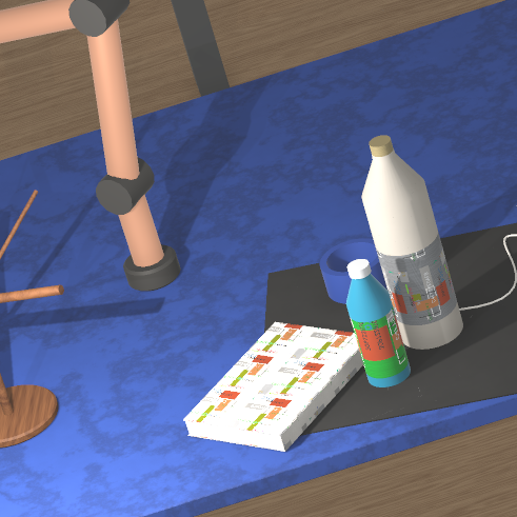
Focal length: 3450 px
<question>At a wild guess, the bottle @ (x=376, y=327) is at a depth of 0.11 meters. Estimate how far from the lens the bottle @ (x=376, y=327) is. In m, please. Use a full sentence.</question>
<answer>The bottle @ (x=376, y=327) has a depth from the camera of 4.64 meters.</answer>
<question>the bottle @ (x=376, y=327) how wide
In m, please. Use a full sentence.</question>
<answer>In reality, the bottle @ (x=376, y=327) is 0.06 meters wide.</answer>
